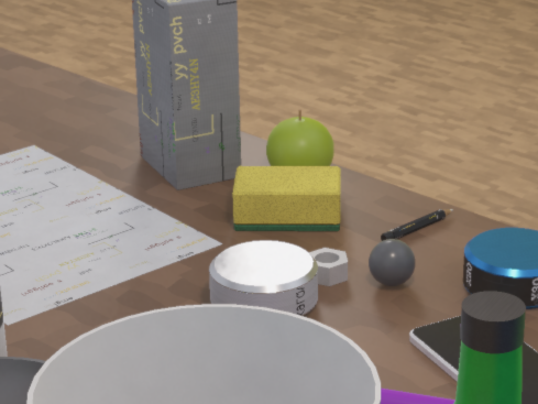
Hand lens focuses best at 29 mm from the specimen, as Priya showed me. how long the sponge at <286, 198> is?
Along its longest axis, the sponge at <286, 198> measures 91 mm.
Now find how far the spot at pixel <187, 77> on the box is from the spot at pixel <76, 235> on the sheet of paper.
Straight-line distance, the spot at pixel <76, 235> on the sheet of paper to the spot at pixel <187, 77> on the box: 173 mm.
